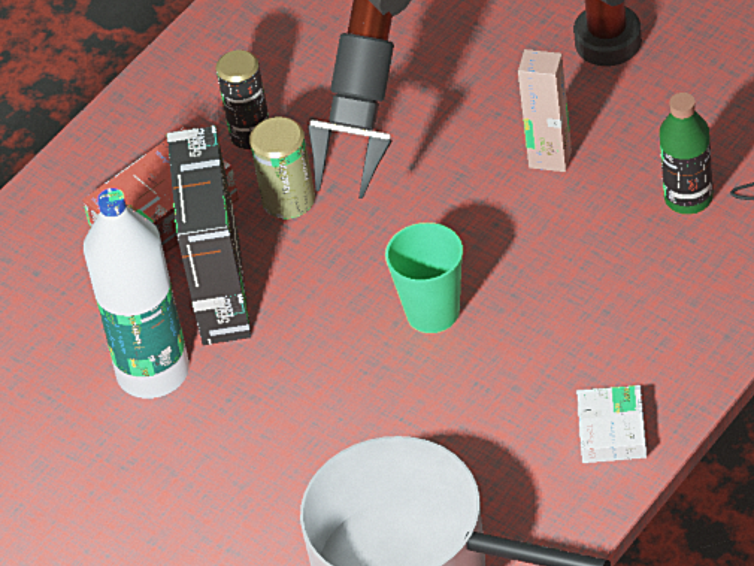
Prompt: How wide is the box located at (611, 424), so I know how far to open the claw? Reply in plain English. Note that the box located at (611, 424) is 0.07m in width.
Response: 0.07m

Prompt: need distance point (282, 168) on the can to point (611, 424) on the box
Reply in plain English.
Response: I get 0.5m.

